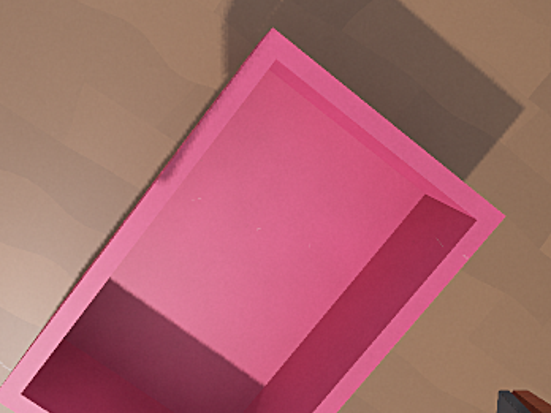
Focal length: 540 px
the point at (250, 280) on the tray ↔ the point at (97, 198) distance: 62 millimetres
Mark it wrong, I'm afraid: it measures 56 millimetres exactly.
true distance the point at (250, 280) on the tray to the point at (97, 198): 56 millimetres
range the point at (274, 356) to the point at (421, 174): 82 millimetres
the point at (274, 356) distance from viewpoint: 183 millimetres
